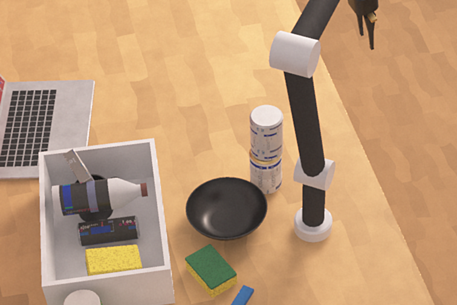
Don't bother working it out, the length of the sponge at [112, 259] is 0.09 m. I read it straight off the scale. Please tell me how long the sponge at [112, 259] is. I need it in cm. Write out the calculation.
Physical size ≈ 9.0 cm (your figure)
There's nothing to calculate: the length is 9.0 cm.
